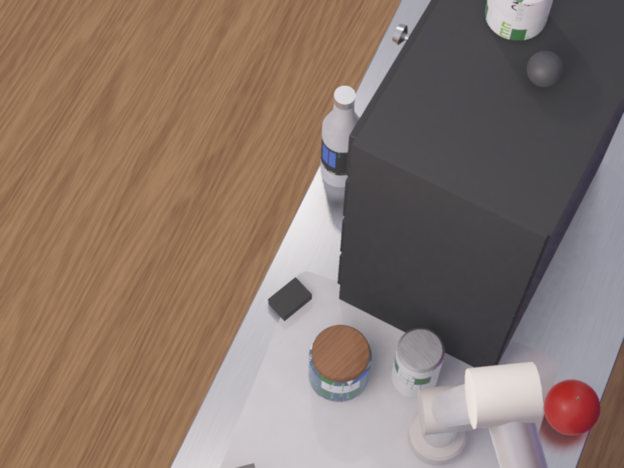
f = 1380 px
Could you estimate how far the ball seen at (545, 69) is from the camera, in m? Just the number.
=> 1.61
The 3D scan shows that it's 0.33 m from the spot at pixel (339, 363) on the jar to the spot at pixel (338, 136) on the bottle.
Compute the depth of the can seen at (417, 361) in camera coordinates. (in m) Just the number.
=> 1.87
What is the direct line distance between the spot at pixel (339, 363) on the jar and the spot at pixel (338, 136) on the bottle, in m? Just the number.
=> 0.33
